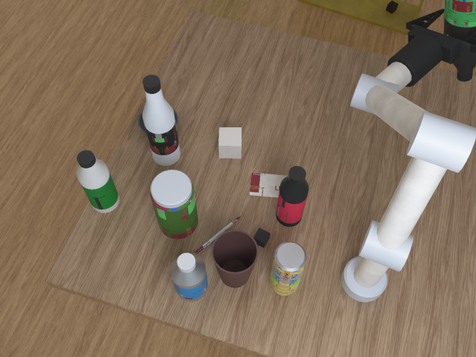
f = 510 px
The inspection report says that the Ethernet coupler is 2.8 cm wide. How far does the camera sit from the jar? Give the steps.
Actual size ≈ 7.4 cm
Endpoints: (153, 207), (195, 200)
Apparent size = √((195 − 153)² + (207 − 200)²) = 43 px
Distance from the camera = focal length × actual size ÷ apparent size = 510 × 7.4 ÷ 43 = 87.8 cm
